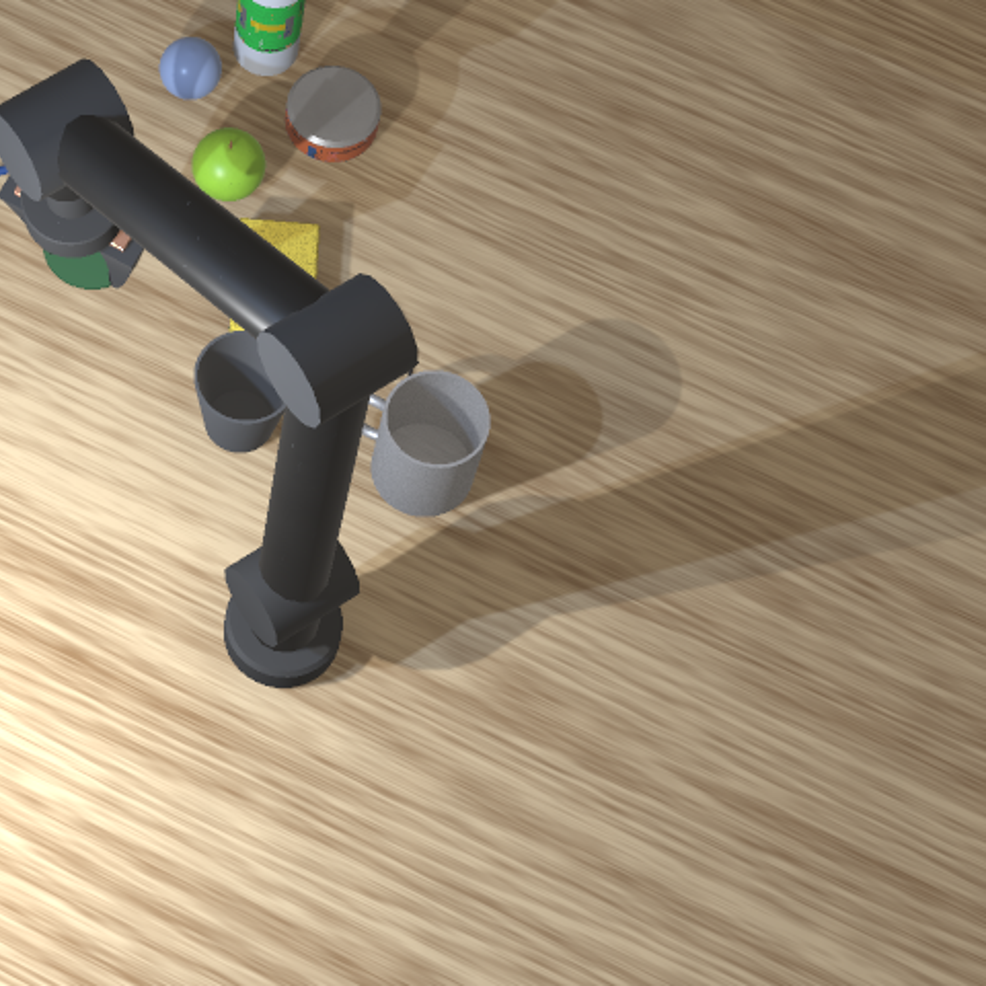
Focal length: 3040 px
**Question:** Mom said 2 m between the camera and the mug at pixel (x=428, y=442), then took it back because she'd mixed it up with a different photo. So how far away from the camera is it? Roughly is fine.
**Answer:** 2.6 m.

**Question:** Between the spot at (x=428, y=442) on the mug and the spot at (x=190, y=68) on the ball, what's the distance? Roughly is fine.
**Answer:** 0.4 m.

